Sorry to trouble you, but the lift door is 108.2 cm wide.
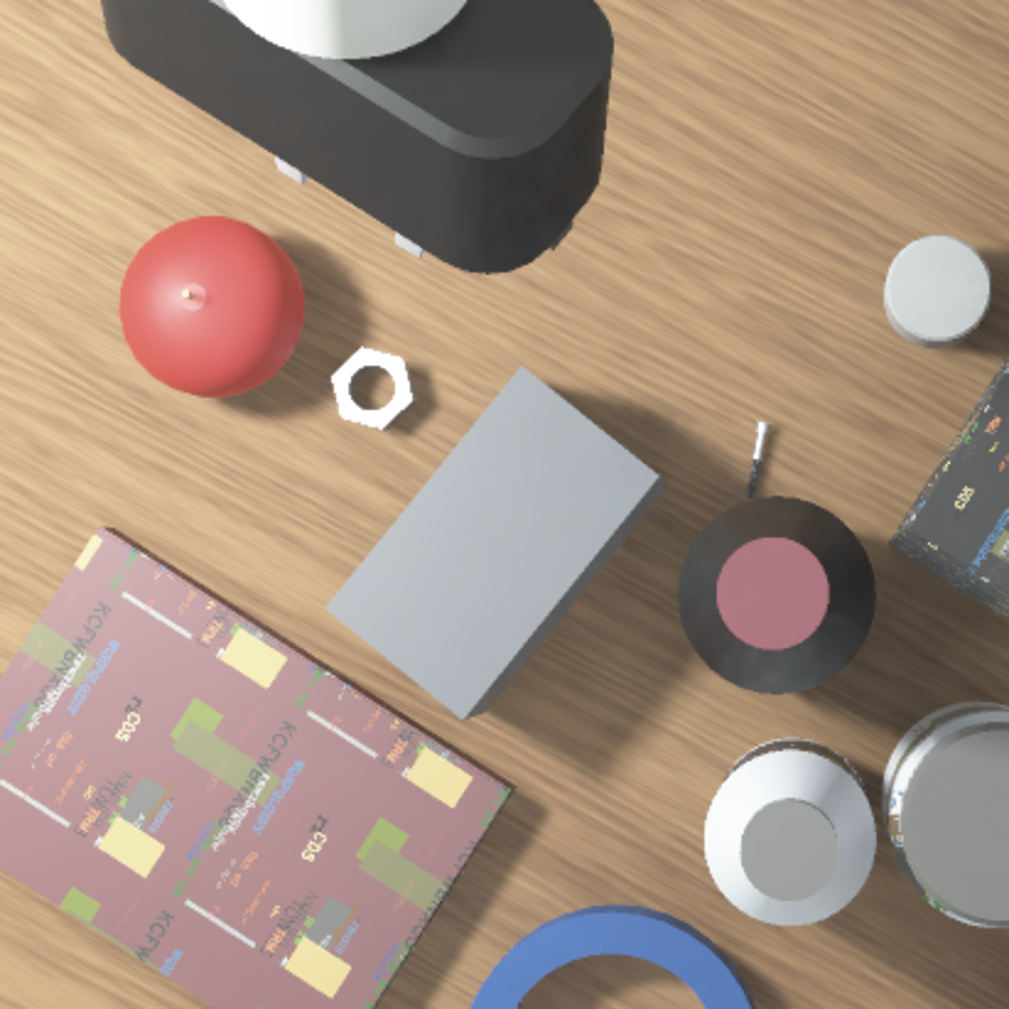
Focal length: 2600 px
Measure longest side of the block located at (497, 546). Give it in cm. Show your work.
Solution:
Depth ≈ 86.5 cm
Opposite edges: (400, 666), (594, 425)
Span in the image = √((594 - 400)² + (666 - 425)²) = 309 px
Actual span = depth · span in the image / focal length = 86.5 · 309 / 2600 = 10.3 cm
